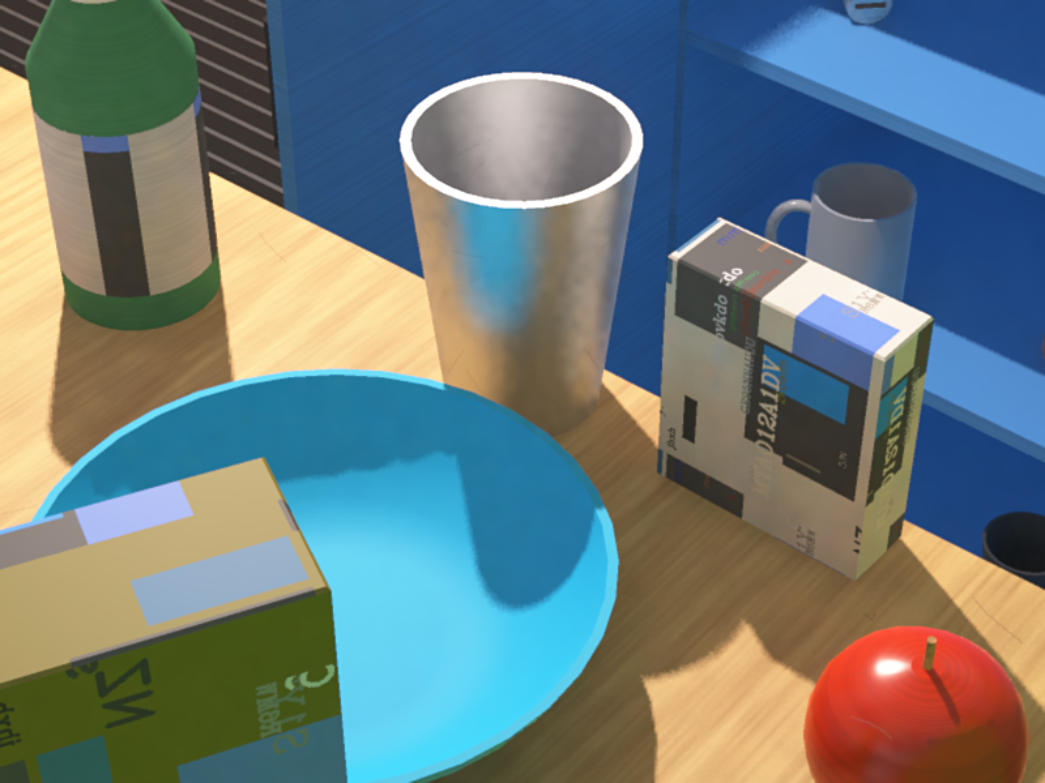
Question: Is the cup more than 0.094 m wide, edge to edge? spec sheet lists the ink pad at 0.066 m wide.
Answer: No

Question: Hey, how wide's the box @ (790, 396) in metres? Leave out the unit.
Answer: 0.083

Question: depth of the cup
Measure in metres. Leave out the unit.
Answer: 0.663

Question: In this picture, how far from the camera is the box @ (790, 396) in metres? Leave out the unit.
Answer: 0.648

